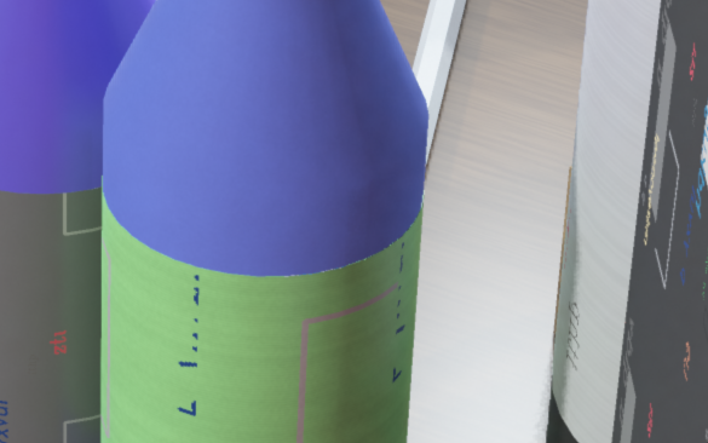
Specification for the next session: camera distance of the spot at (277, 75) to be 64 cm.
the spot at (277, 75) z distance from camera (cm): 51.1
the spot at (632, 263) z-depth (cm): 51.8
